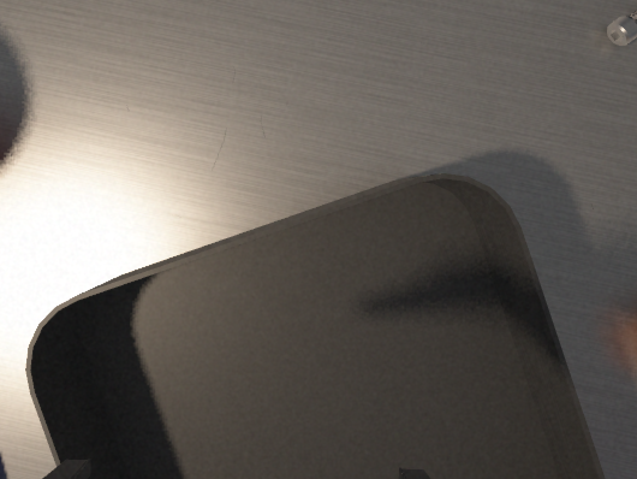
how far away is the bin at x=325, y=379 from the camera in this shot 0.269 m
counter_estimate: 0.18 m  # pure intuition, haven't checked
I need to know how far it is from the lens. 0.269 m
